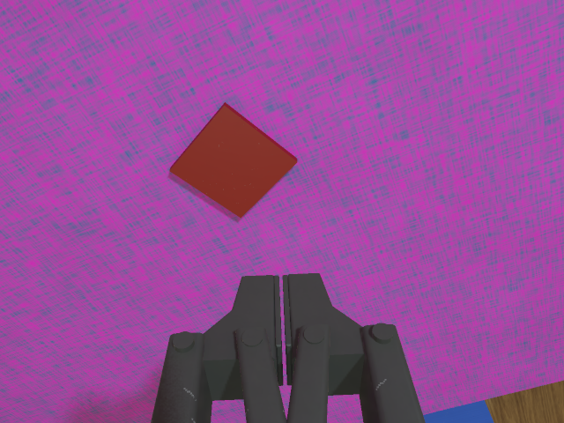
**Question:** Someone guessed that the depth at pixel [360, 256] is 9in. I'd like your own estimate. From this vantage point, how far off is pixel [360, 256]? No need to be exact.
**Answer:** 11in

